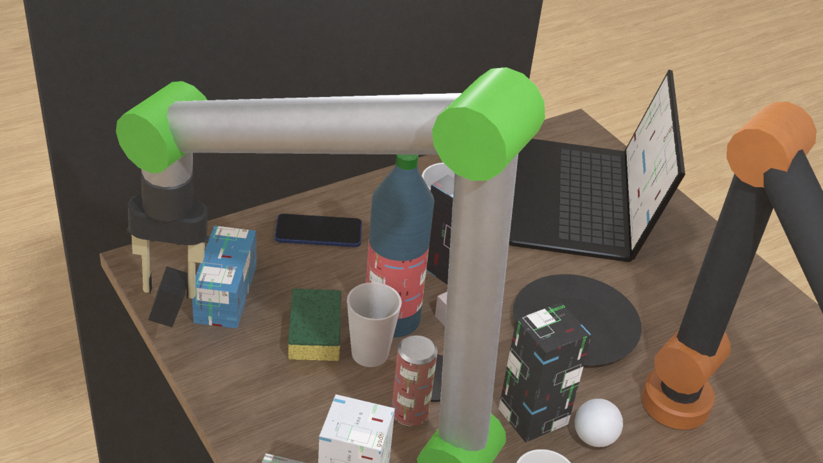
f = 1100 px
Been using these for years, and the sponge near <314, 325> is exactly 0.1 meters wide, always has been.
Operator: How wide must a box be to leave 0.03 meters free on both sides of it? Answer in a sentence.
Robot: That comes to 0.16 meters.
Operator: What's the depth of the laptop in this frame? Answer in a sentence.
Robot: It's 2.67 meters away.
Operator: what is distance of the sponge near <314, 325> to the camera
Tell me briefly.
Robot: 2.19 meters from the camera.
